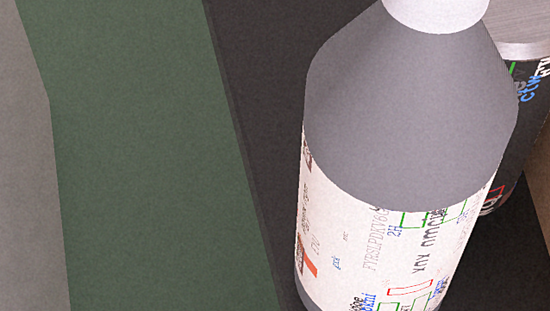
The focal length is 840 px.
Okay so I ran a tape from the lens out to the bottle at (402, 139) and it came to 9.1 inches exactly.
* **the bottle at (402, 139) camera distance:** 9.1 inches
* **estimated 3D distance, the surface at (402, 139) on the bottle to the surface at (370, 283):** 3.1 inches
